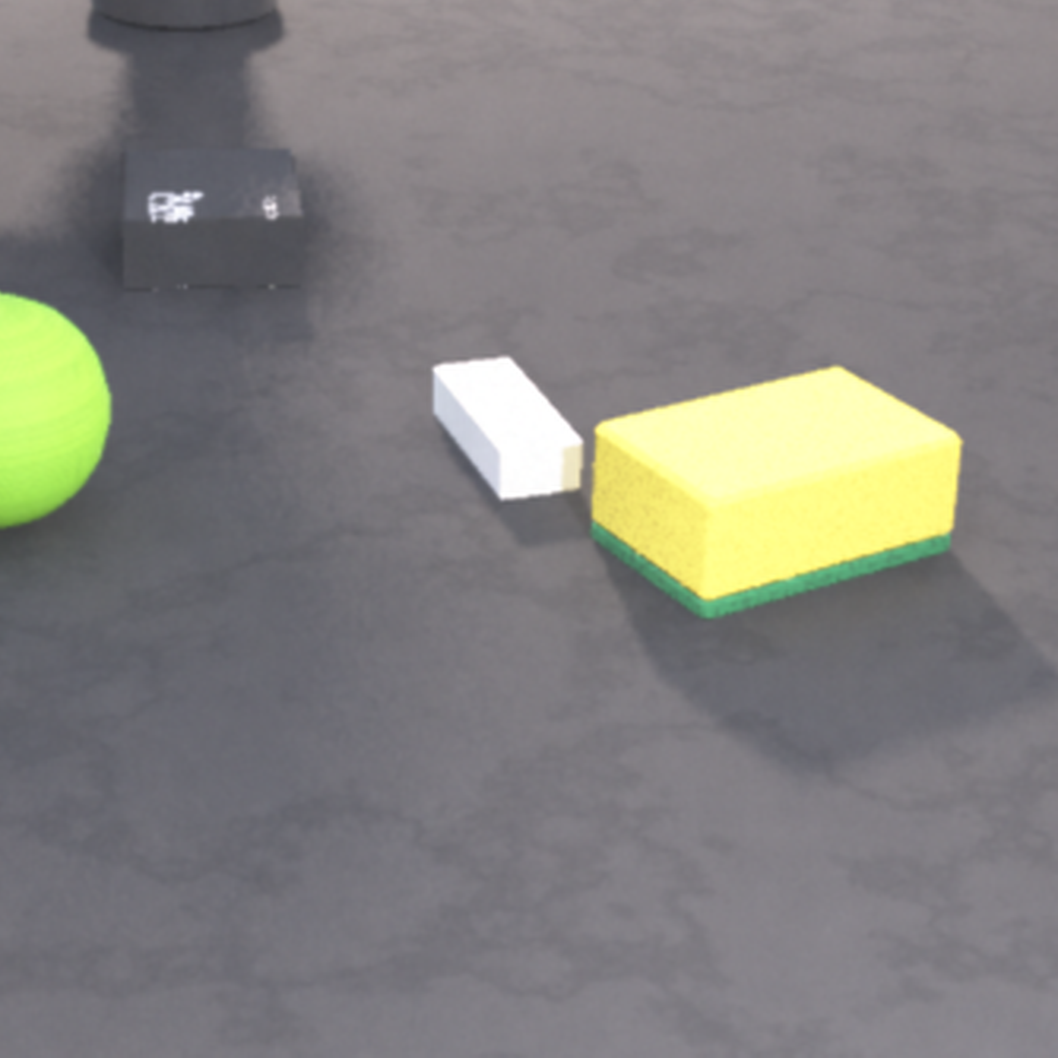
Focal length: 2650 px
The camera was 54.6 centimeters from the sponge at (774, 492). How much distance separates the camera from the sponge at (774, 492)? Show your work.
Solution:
Distance = 54.6 cm, as given
So the depth is 54.6 cm.
